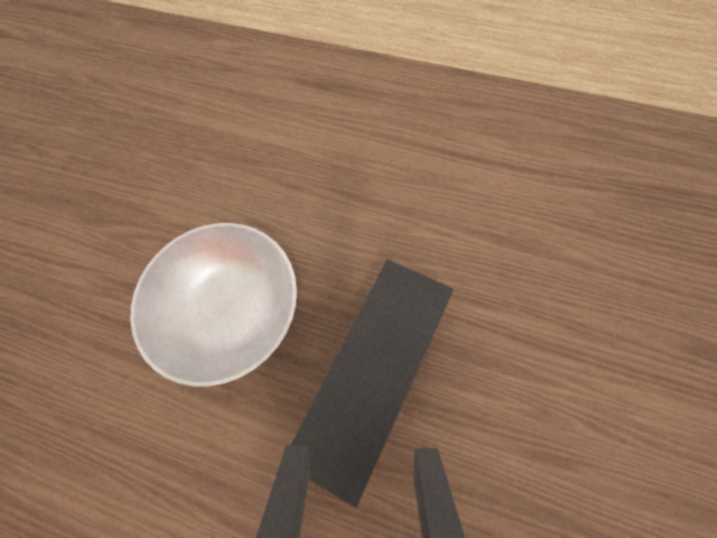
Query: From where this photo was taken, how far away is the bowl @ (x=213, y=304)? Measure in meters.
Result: Approx. 0.354 meters.
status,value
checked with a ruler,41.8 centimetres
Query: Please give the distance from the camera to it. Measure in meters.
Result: 0.418 meters.
